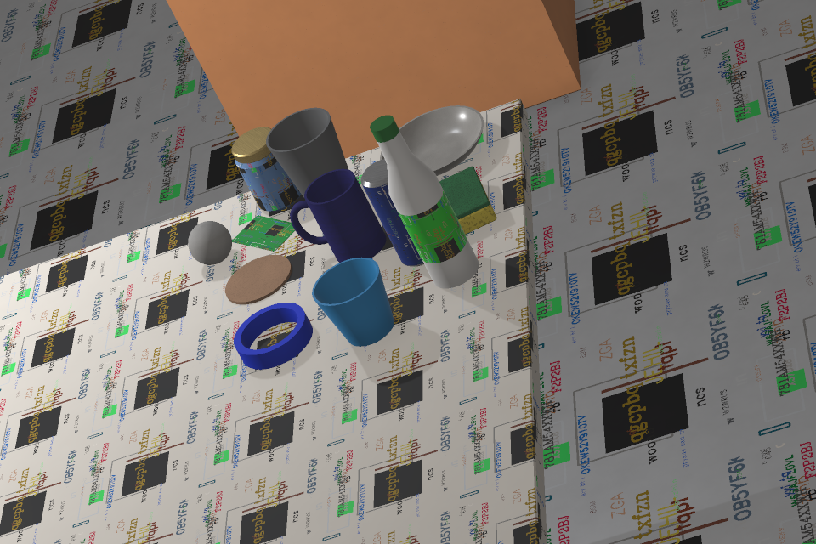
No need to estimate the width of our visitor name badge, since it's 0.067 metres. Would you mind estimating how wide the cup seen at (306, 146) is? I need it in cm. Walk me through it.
Depth ≈ 356.1 cm
Opposite edges: (281, 165), (335, 131)
Apparent span = √((335 − 281)² + (165 − 131)²) = 64 px
Focal length ≈ 2800 px
Actual span = depth × apparent span ÷ focal length = 356.1 × 64 ÷ 2800 = 8.1 cm
